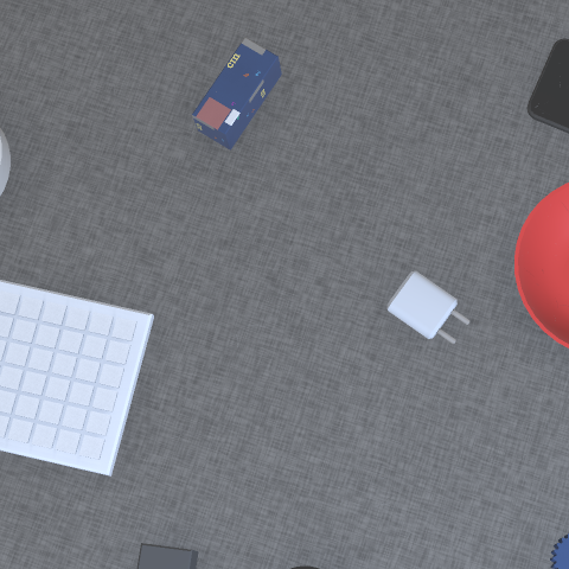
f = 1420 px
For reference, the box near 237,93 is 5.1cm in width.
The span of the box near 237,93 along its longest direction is 10.3cm.
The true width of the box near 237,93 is 5.1cm.
